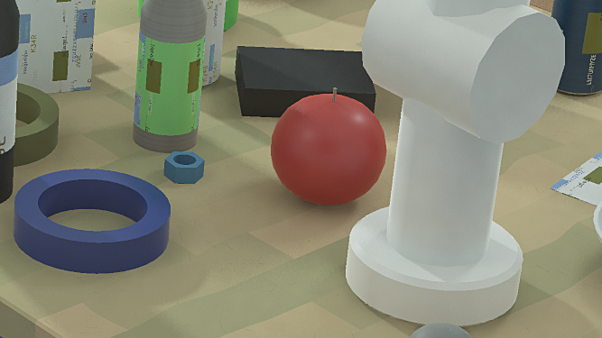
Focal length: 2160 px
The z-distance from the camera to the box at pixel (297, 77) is 1.71 m.
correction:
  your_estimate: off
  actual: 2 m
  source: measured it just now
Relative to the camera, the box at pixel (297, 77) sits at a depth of 2 m.
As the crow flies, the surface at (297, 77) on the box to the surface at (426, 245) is 0.37 m.
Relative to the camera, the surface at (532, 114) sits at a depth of 1.64 m.
